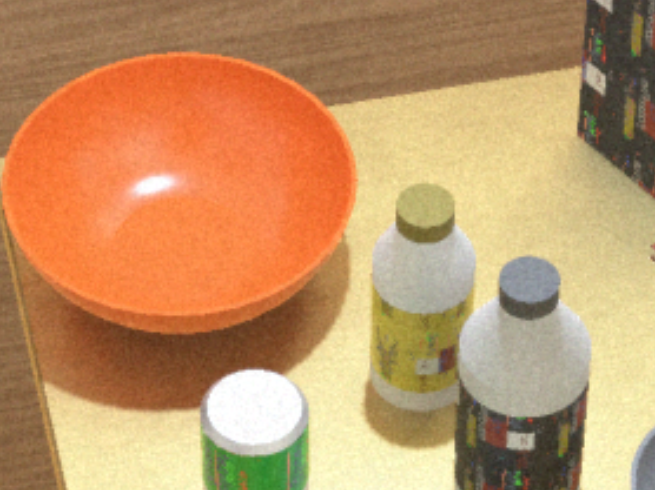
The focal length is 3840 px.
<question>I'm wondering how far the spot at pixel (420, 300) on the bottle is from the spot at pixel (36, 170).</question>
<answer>~0.25 meters</answer>
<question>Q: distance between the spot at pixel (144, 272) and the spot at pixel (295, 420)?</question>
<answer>0.26 meters</answer>
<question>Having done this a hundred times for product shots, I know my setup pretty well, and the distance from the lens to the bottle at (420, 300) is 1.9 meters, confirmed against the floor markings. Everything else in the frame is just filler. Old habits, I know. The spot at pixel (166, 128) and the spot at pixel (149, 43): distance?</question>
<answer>Straight line: 0.38 meters.</answer>
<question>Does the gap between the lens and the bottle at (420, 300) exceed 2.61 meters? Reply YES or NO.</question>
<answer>NO.</answer>
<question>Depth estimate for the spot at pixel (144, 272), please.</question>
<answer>2.02 meters.</answer>
